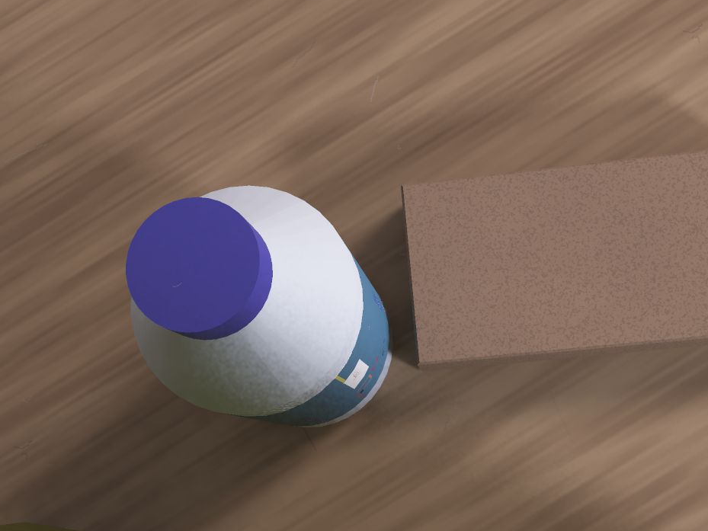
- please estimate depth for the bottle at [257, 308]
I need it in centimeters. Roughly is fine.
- The bottle at [257, 308] has a depth from the camera of 22 cm.
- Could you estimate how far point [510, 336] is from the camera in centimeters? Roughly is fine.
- Seen from the camera, point [510, 336] lies at a depth of 31 cm.
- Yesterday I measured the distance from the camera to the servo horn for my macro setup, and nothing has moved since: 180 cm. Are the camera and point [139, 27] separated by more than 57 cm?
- no
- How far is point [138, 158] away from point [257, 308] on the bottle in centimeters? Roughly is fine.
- In the real scene, point [257, 308] on the bottle and point [138, 158] are separated by 17 cm, point to point.
